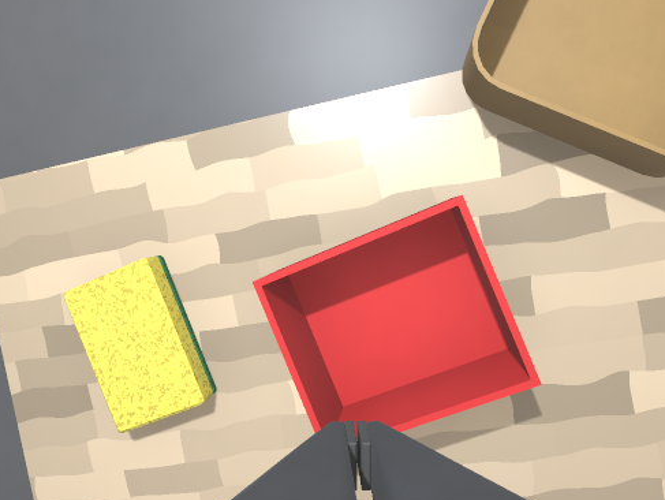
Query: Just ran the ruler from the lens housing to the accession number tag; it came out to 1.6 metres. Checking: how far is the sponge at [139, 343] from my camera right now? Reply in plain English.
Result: Measured from the camera, the sponge at [139, 343] is 0.339 metres away.
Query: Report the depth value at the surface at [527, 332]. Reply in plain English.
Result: The surface at [527, 332] is at a depth of 0.327 metres.
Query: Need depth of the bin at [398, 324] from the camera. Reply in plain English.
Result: The bin at [398, 324] sits 0.336 metres from the camera.
